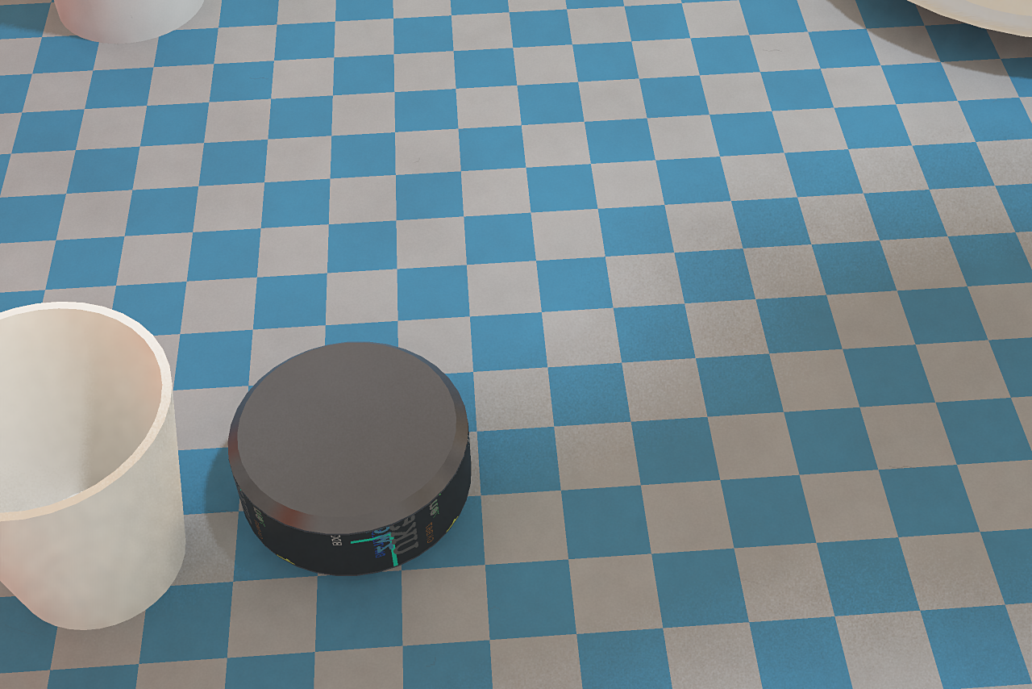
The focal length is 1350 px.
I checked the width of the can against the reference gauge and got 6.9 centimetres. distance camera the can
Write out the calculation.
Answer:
Real size = 6.9 cm (from the question)
Edges: (237, 490), (468, 427)
Apparent size = √((468 - 237)² + (490 - 427)²) = 239 px
Distance from the camera = focal length · real size / apparent size = 1350 · 6.9 / 239 = 39.0 cm
